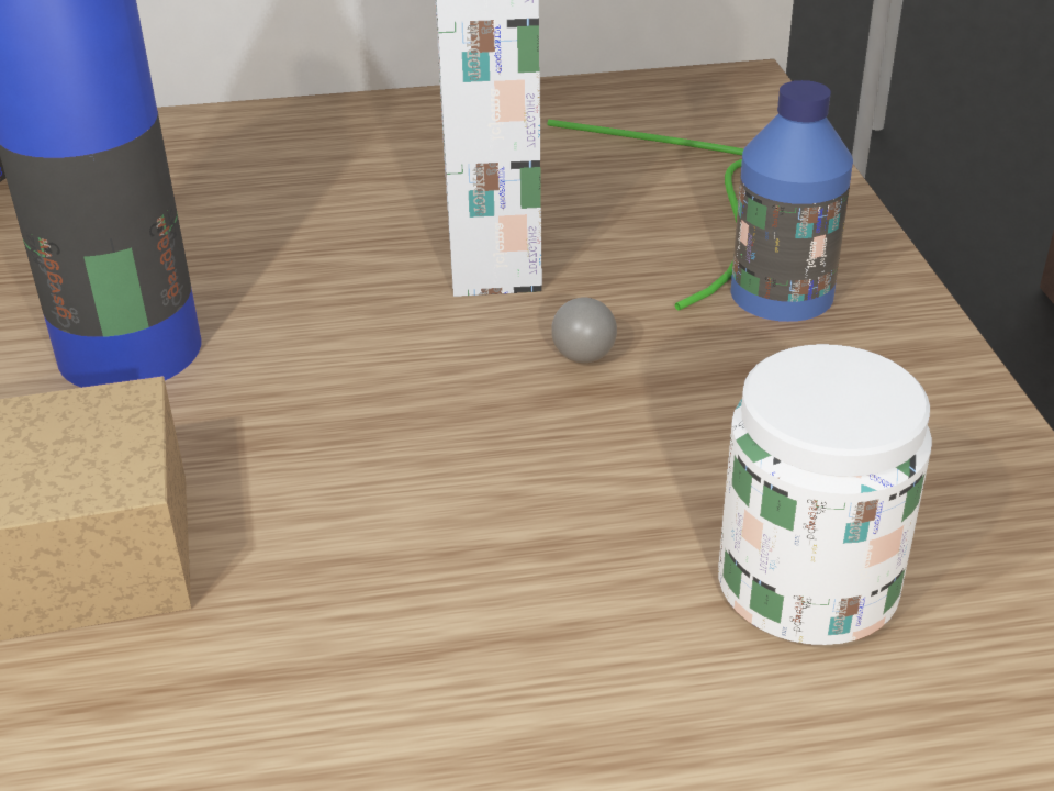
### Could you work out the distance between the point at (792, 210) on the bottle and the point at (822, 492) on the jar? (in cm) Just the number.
28.2

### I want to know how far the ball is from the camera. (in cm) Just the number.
80.7

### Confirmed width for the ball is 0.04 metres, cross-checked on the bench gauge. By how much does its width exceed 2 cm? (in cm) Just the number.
2

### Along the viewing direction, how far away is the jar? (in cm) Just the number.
60.6

